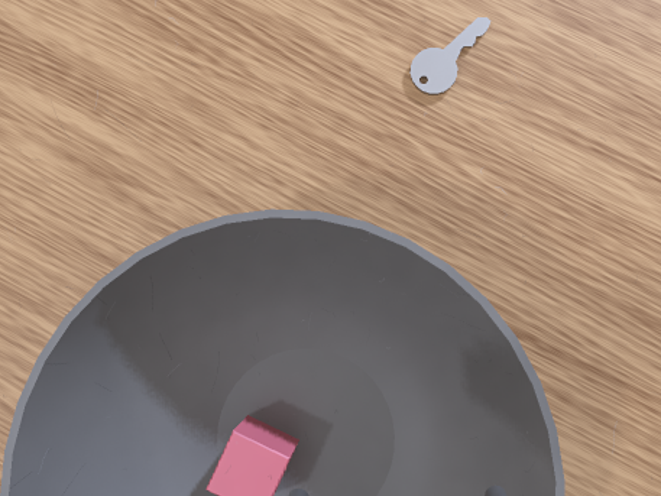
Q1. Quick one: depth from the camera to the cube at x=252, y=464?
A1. 0.245 m

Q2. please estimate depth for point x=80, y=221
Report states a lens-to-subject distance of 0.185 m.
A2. 0.185 m

